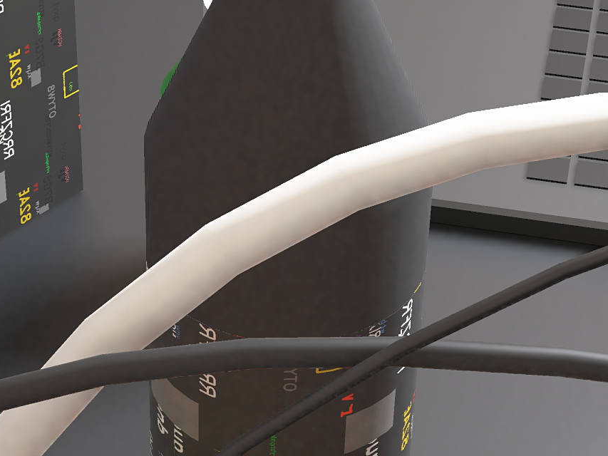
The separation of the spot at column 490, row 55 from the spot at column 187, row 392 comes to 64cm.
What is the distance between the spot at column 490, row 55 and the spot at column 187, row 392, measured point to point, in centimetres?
64 centimeters
